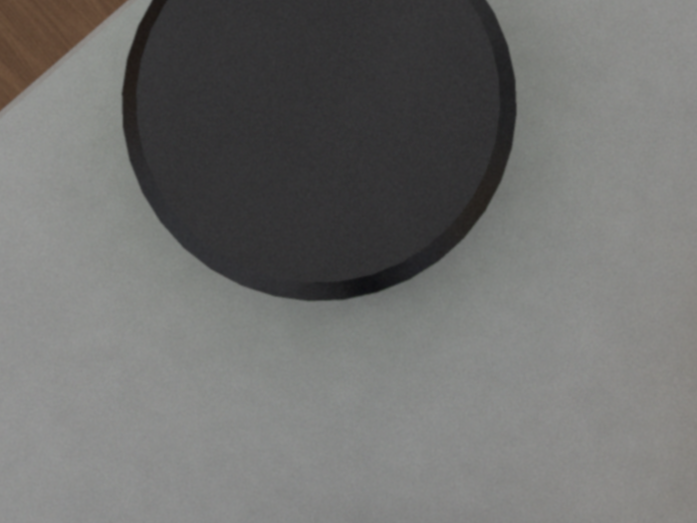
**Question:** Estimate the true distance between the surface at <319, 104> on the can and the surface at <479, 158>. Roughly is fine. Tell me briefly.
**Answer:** 4 cm or so.

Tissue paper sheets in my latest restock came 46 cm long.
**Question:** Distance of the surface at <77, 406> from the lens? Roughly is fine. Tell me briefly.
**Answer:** Roughly 29 cm from the viewpoint.

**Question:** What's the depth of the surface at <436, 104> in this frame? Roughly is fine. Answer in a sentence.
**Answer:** I'd estimate 25 cm.

